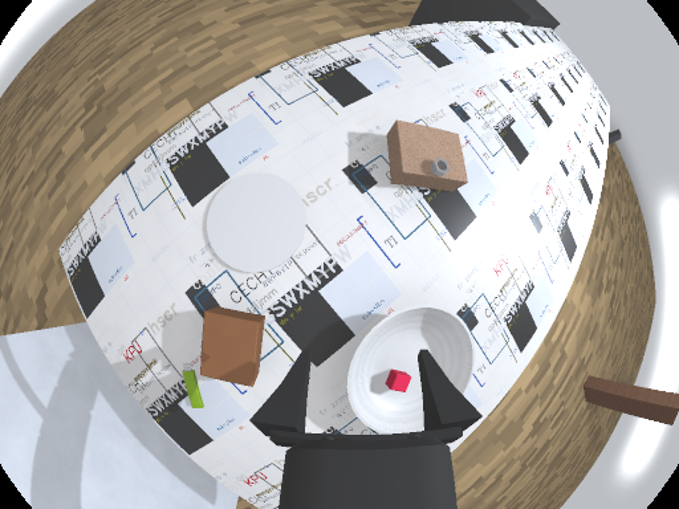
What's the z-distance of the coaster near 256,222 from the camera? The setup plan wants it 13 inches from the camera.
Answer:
That's 8.6 inches.
